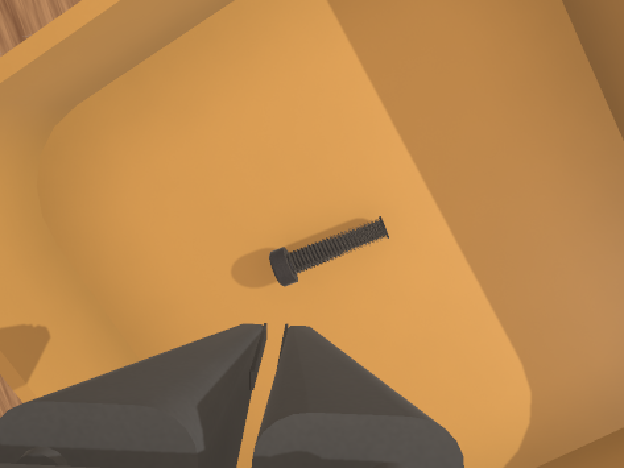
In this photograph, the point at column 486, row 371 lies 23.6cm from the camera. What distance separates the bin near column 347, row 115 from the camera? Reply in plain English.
The depth is 21.4cm.

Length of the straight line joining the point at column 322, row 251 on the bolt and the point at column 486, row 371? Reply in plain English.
Straight line: 9.3cm.

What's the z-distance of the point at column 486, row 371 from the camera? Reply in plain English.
23.6cm.

